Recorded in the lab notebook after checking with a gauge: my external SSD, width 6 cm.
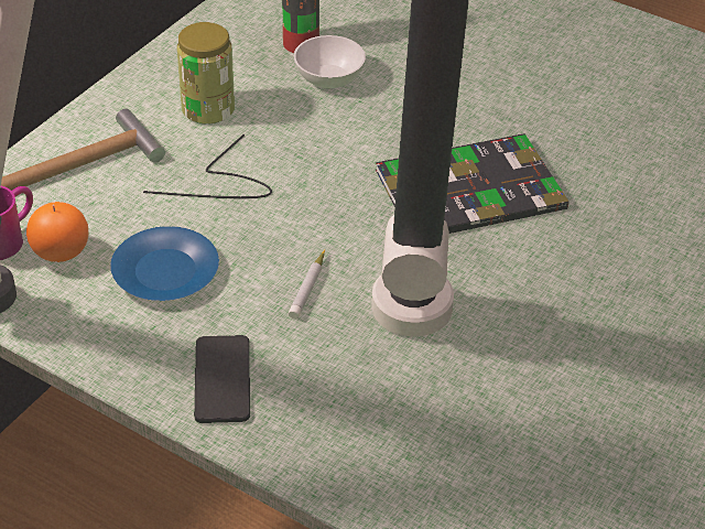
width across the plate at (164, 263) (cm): 15
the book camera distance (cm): 211
